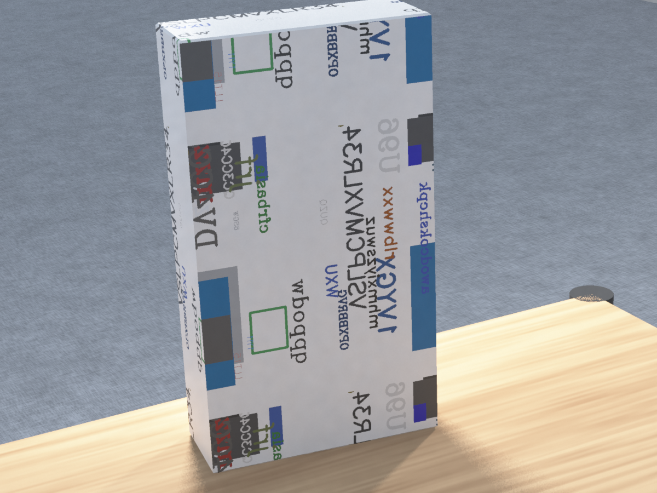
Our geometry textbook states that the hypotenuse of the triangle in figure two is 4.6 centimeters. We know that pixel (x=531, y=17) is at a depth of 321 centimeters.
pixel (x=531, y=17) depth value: 321 centimeters
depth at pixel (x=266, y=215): 38.7 centimeters
